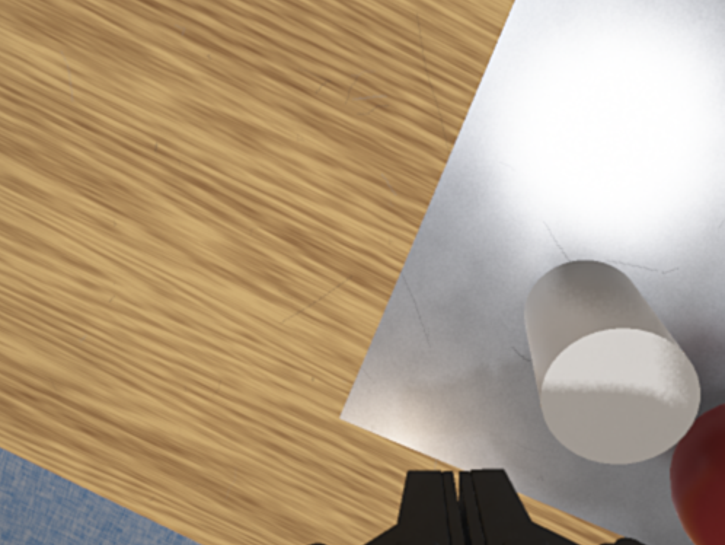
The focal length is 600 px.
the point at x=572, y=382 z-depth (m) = 0.152
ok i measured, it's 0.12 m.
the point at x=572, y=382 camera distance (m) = 0.12
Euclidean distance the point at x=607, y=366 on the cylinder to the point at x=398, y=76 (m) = 0.085
